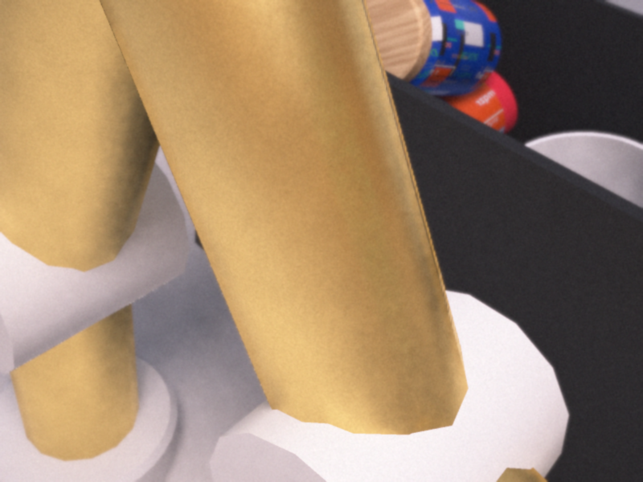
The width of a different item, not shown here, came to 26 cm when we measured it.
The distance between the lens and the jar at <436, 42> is 42.6 cm.
